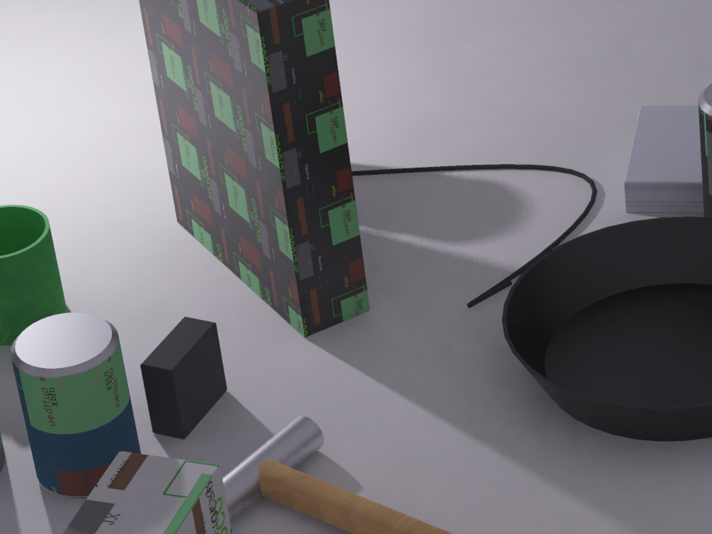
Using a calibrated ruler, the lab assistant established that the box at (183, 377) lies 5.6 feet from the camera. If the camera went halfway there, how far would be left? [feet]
2.8 feet
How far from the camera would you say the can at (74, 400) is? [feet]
5.4 feet
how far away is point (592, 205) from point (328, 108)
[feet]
0.8 feet
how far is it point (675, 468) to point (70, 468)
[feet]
1.2 feet
